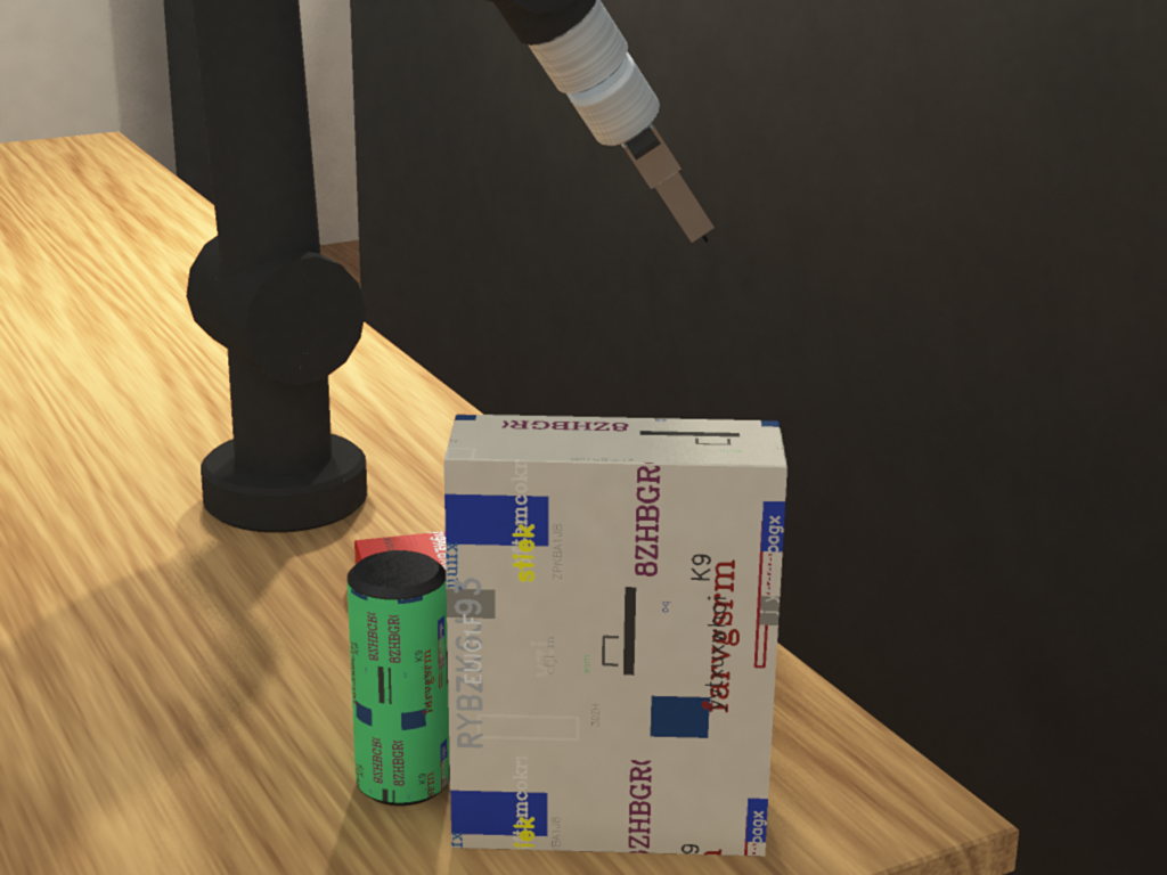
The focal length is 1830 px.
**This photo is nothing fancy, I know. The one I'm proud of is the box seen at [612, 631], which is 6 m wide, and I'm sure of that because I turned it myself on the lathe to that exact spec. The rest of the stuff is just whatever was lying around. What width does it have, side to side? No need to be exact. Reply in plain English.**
I think there's been a mix-up: it looks like 6 inches, not 6 m.

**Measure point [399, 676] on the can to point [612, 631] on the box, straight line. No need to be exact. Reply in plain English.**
approx 5 inches

